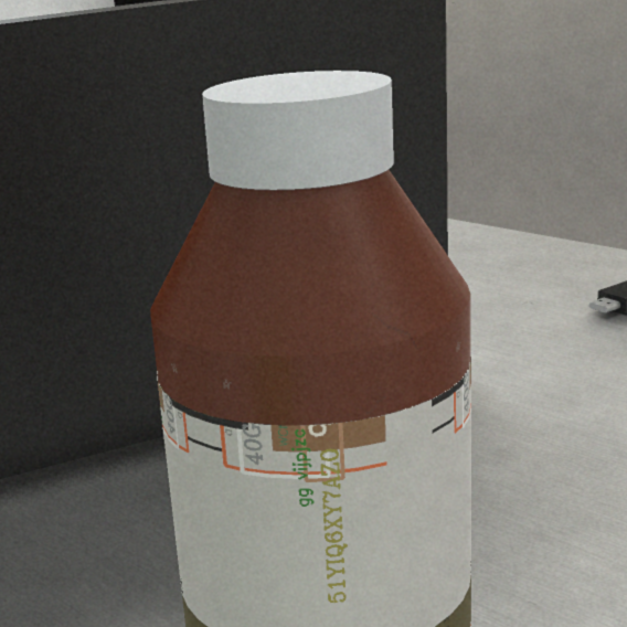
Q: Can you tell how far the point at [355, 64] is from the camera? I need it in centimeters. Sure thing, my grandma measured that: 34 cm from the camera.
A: From what you told me, 34 cm.
